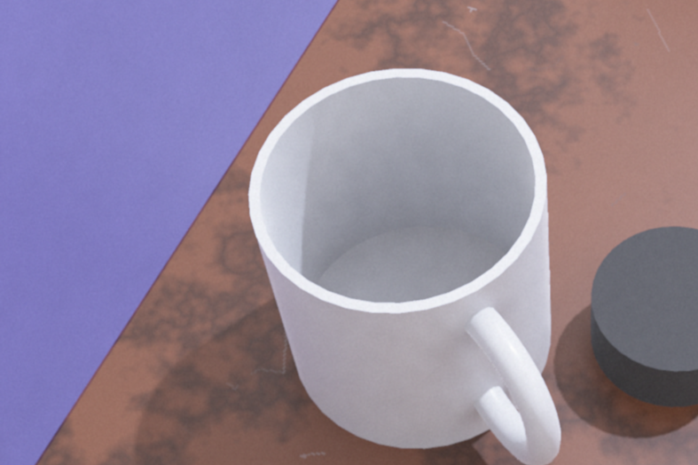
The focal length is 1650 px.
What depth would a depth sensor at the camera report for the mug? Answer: Measured from the camera, the mug is 0.56 m away.
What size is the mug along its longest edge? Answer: The longest visible dimension of the mug is 0.12 m.
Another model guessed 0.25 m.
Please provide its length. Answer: The true length of the mug, not its pixel size, is 0.12 m.
